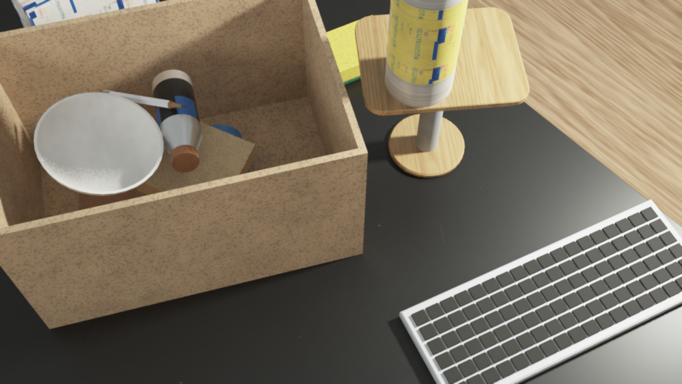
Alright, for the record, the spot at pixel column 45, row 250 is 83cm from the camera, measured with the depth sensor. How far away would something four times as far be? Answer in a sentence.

It works out to 332cm.

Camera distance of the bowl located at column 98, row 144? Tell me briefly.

92.2cm from the camera.

